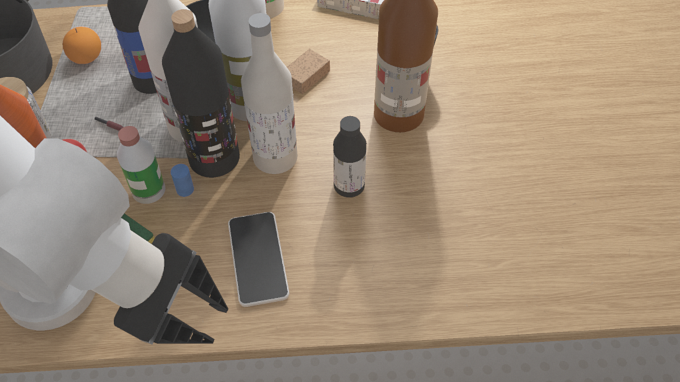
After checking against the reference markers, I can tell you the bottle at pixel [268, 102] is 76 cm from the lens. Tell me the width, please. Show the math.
Distance from the camera ≈ 76.0 cm (as stated)
Edge pixels: (243, 95), (292, 91)
Size in pixels = √((292 − 243)² + (95 − 91)²) = 49 px
Focal length ≈ 710 px
Actual size = distance from the camera × size in pixels ÷ focal length = 76.0 × 49 ÷ 710 = 5.2 cm
